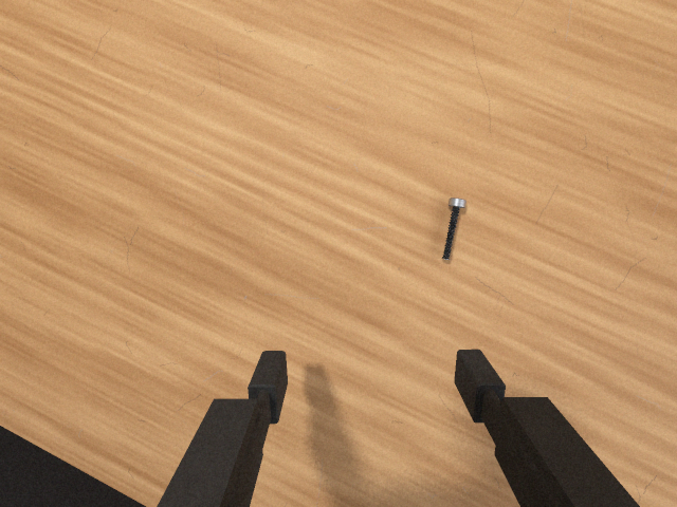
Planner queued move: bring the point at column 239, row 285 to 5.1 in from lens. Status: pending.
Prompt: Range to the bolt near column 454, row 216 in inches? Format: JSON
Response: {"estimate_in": 6}

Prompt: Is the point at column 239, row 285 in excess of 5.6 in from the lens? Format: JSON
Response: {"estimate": true}

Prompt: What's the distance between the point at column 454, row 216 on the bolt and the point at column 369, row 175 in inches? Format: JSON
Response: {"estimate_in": 1.7}

